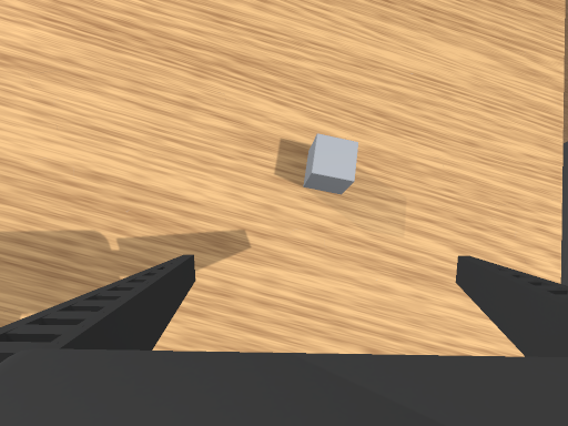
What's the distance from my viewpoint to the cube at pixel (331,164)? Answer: 226 mm
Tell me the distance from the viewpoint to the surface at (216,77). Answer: 265 mm
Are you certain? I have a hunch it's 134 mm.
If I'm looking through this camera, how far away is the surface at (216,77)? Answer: 265 mm
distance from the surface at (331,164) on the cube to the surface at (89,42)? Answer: 211 mm
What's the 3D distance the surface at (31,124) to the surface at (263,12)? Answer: 202 mm
